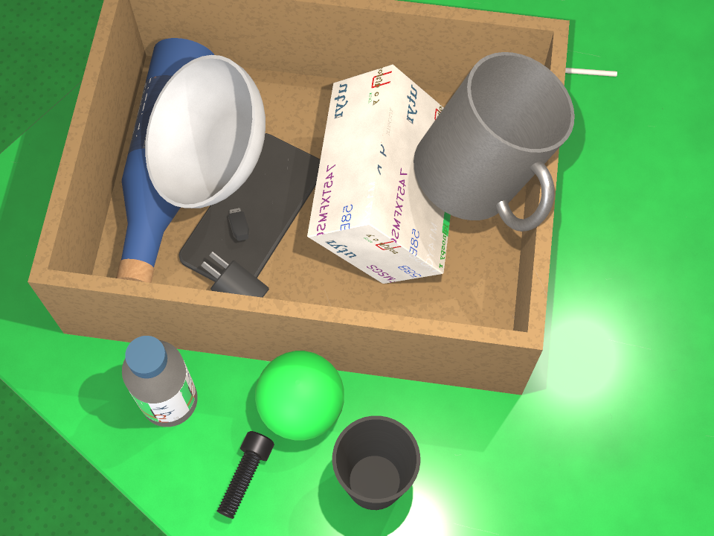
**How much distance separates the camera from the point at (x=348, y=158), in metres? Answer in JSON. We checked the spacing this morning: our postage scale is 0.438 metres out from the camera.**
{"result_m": 0.949}

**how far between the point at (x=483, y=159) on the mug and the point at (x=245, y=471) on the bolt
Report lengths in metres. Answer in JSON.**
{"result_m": 0.317}

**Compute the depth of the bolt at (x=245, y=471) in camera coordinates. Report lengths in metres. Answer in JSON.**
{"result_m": 0.934}

